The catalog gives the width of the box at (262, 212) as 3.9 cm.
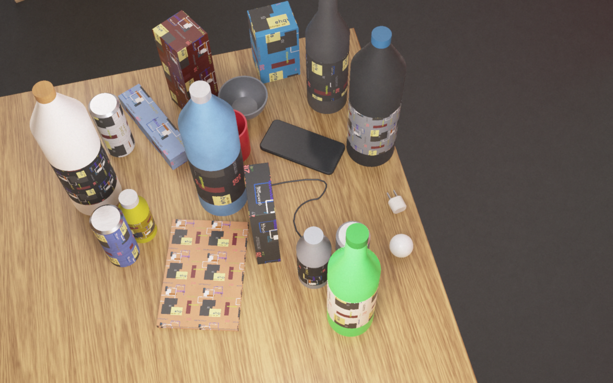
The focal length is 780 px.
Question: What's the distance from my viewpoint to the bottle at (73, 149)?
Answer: about 117.8 cm

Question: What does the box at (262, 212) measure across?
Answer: 3.9 cm

